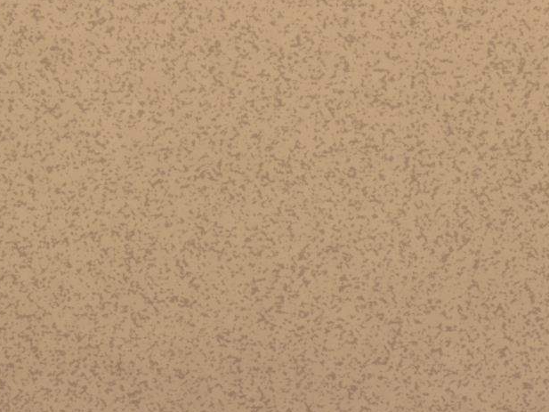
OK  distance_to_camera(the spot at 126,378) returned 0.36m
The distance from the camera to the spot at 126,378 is 0.36m.
